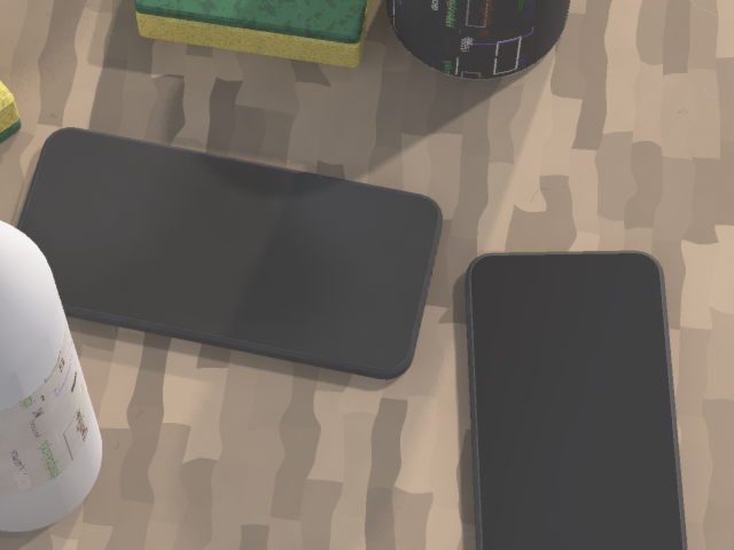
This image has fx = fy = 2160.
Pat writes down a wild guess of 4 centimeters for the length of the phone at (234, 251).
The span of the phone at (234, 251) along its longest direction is 16 centimeters.
